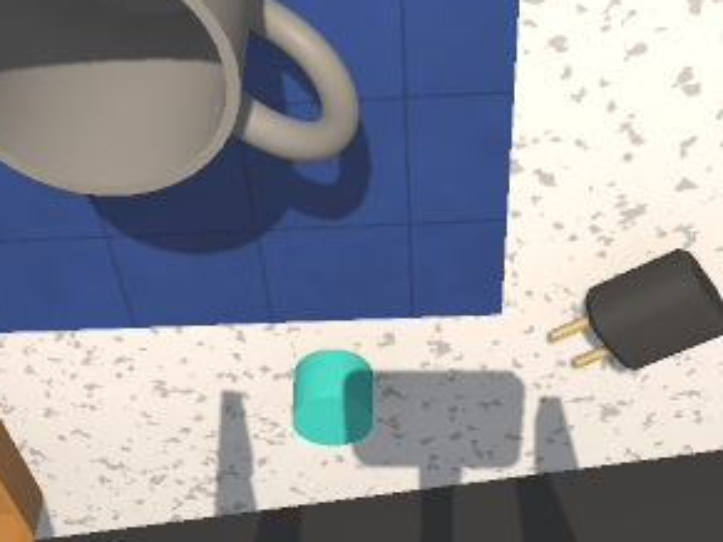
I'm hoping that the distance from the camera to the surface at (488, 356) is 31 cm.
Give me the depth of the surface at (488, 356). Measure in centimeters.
43.1
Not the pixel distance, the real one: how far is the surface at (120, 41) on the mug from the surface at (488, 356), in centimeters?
19.8
